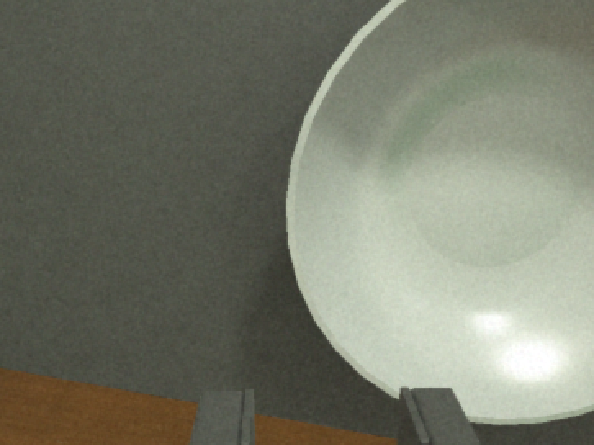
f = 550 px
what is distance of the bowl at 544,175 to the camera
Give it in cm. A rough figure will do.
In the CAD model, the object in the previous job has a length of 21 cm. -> 25
